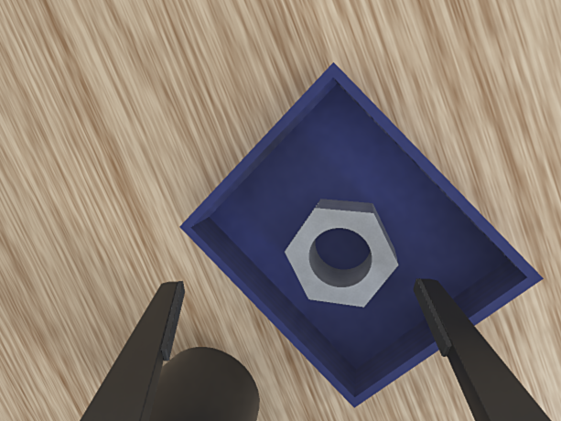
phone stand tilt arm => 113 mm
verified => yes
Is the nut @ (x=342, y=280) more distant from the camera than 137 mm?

Yes.

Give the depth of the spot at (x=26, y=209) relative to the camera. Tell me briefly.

Roughly 208 mm.

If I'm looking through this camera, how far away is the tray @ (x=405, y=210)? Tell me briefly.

Approximately 163 mm.

